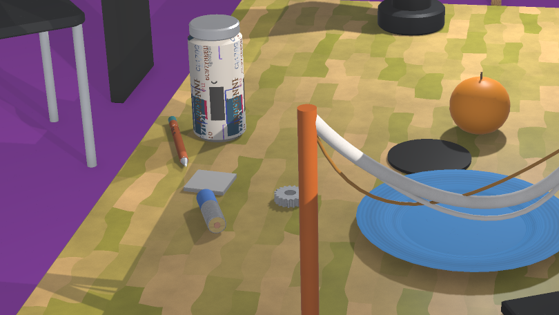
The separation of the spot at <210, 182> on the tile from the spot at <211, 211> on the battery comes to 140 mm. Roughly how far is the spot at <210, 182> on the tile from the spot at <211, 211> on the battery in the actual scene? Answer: 140 mm
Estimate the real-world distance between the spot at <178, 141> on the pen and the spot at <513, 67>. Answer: Roughly 727 mm
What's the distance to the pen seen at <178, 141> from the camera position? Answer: Roughly 1935 mm
